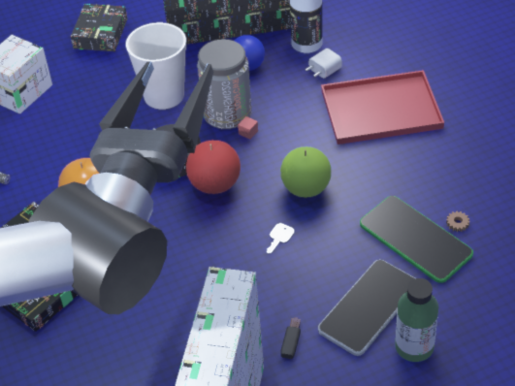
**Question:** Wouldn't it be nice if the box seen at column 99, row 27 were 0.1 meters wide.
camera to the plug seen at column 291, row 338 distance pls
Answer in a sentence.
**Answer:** It's about 1.38 meters away.

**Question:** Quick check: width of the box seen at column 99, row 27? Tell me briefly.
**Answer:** Around 0.08 meters, I'd say.

